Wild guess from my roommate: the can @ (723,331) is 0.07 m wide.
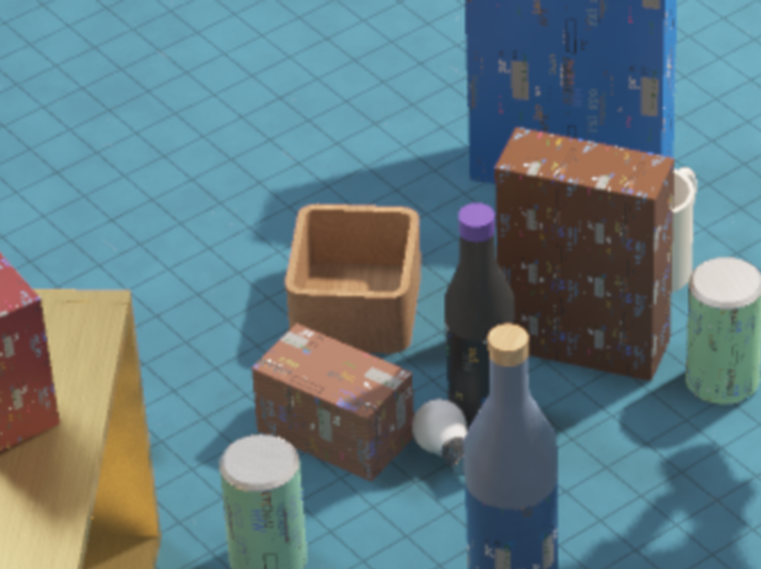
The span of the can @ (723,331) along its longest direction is 0.13 m.
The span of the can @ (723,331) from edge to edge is 0.06 m.
